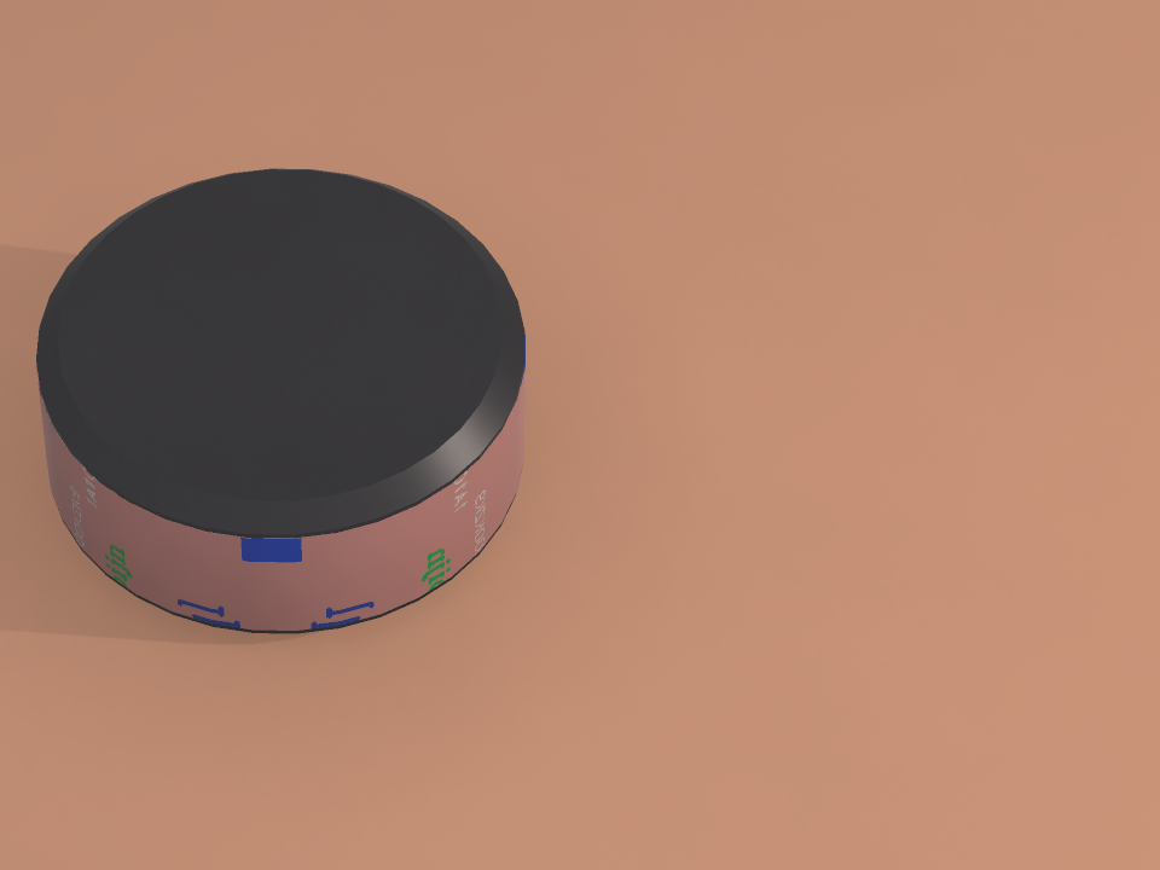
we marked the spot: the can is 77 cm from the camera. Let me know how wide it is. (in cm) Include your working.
Distance from the camera = 77.0 cm (your figure)
Opposite edges: (40, 401), (523, 401)
Size in the image = 523 - 40 = 483 px
Focal length ≈ 4500 px
Real size = distance from the camera × size in the image / focal length = 77.0 × 483 / 4500 = 8.3 cm
